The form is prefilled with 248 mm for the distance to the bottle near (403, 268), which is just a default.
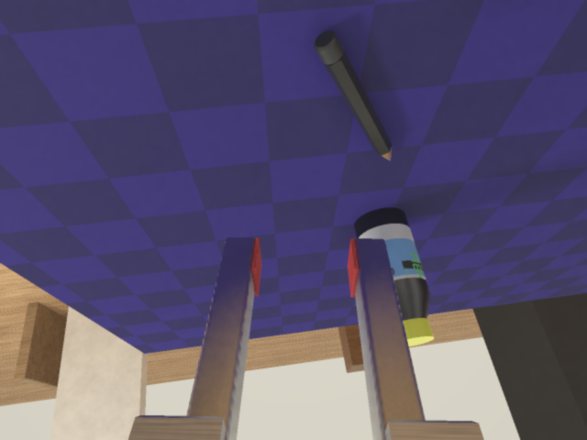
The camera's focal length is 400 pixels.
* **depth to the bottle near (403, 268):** 295 mm
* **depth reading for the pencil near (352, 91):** 194 mm
